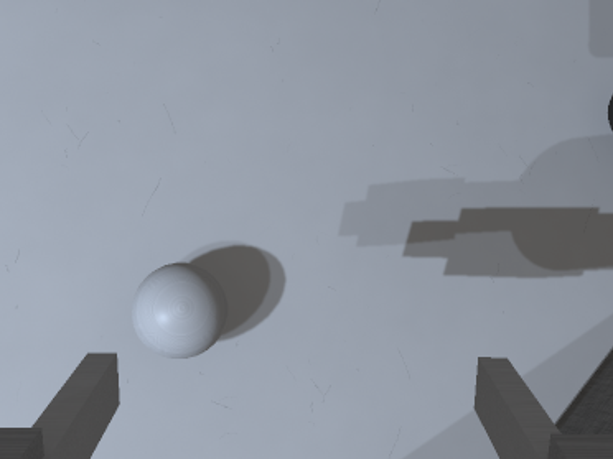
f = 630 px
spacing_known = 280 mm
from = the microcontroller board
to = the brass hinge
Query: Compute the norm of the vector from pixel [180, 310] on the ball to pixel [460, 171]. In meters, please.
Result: 0.164 m
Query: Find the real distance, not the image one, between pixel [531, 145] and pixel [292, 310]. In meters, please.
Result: 0.158 m
